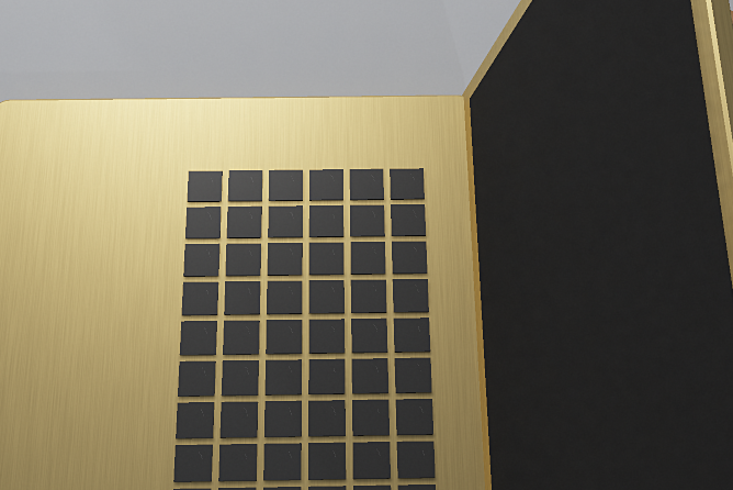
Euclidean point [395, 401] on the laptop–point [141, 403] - 11 cm
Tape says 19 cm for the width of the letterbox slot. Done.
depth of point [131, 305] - 55 cm
